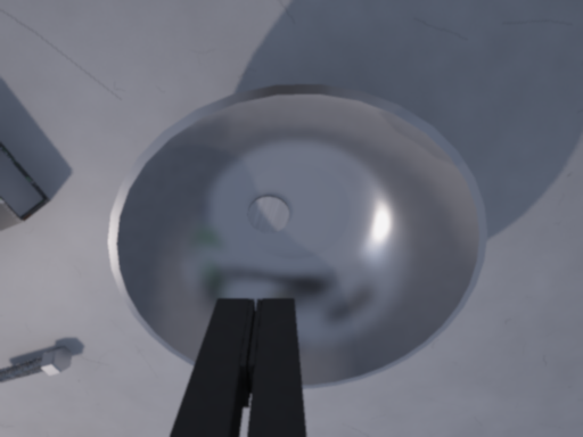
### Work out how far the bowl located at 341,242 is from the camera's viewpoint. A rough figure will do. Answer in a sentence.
Along the camera's viewing axis, the bowl located at 341,242 is 20 centimetres out.

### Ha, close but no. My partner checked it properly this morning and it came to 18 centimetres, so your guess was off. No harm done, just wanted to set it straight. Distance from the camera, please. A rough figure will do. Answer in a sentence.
The distance between the lens and the bowl located at 341,242 is 18 centimetres.

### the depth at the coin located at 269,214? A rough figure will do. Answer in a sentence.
Seen from the camera, the coin located at 269,214 lies at a depth of 17 centimetres.

